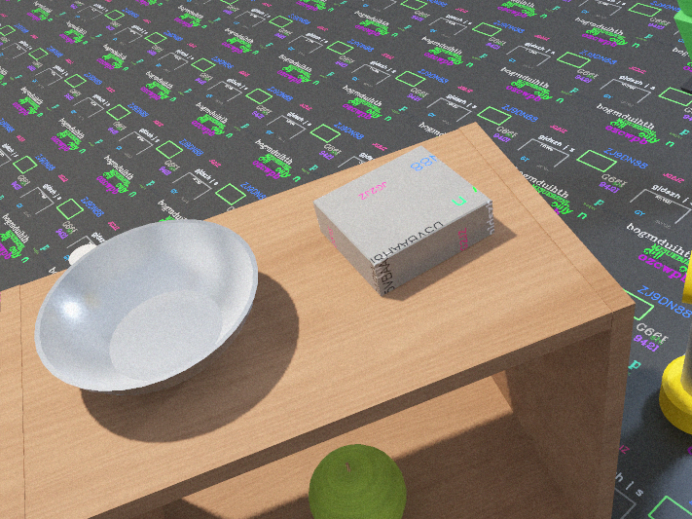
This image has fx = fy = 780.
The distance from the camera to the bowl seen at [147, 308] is 48cm.
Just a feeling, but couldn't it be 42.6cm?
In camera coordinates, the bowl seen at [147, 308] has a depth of 48cm.
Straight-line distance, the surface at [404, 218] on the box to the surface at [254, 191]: 58.8cm.
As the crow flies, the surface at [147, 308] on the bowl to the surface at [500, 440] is 35cm.
